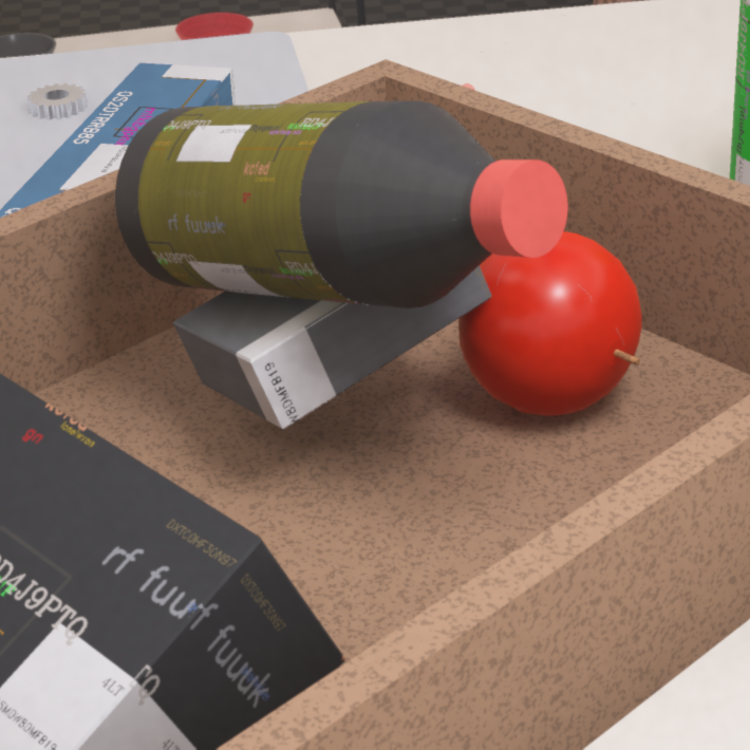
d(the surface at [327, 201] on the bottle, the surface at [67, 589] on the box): 15.8 cm.
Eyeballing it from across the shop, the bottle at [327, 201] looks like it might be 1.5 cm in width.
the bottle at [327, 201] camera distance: 58.2 cm.
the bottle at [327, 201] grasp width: 6.6 cm.
